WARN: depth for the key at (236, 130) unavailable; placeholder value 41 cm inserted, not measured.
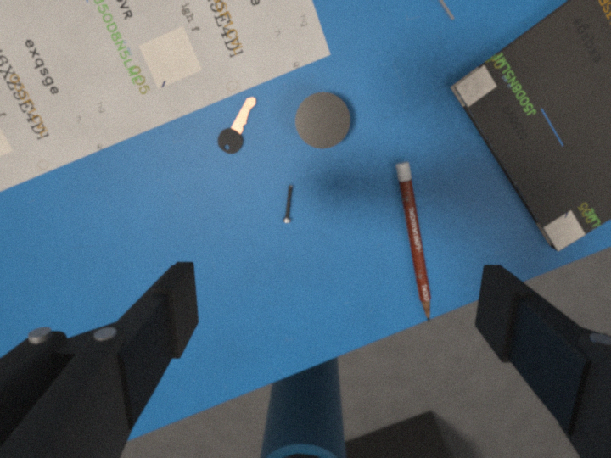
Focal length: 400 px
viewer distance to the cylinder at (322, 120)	29 cm.
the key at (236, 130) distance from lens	32 cm.
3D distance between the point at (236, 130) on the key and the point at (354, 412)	130 cm.
